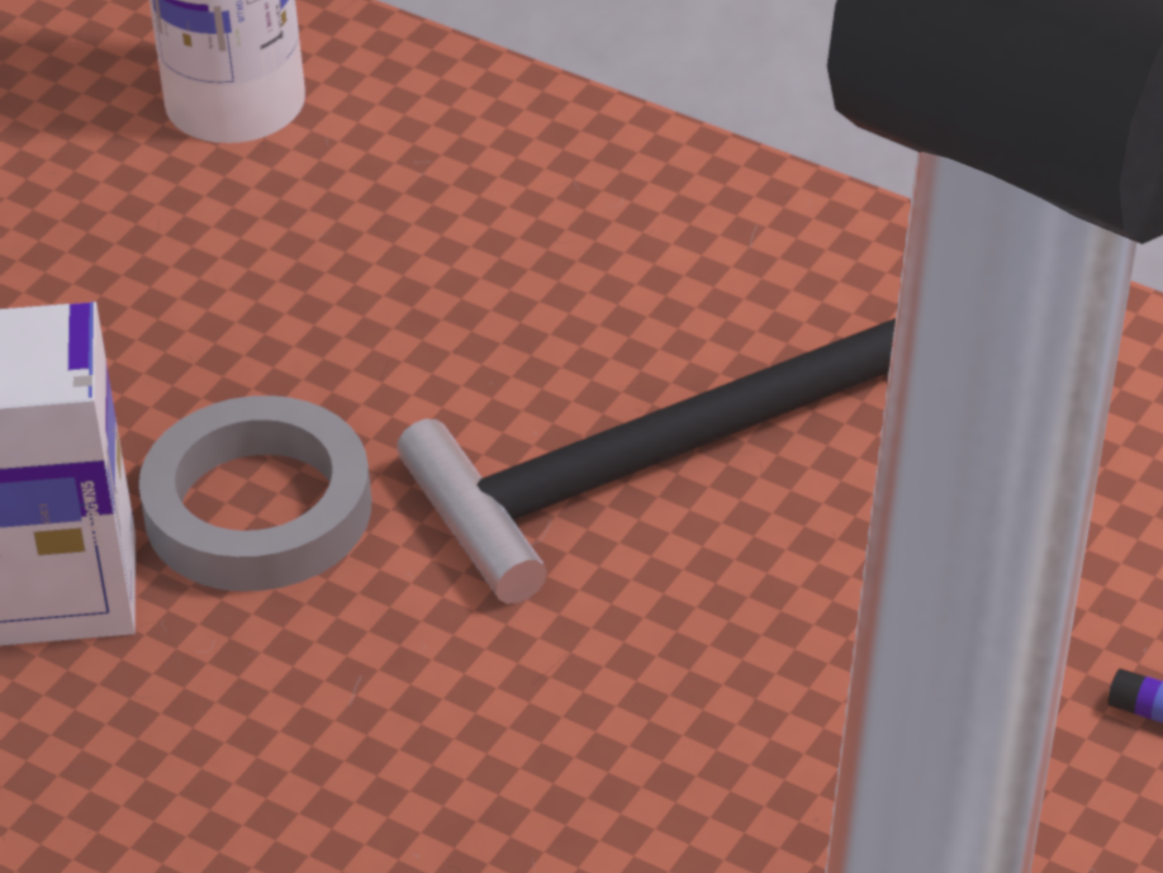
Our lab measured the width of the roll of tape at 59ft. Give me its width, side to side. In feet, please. 59ft can't be right. It looks like about 0.4ft.
